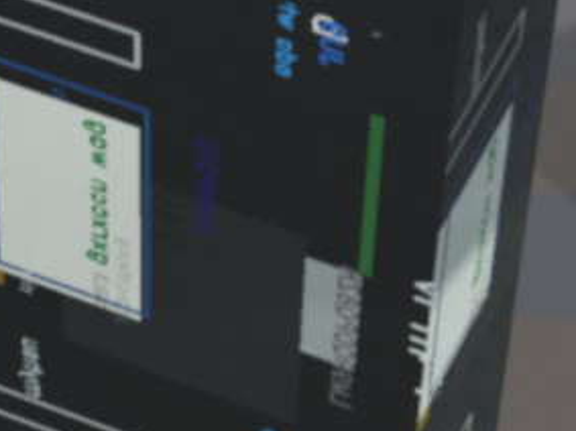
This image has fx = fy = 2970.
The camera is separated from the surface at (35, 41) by 37cm.
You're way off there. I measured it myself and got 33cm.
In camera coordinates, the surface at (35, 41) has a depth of 33cm.
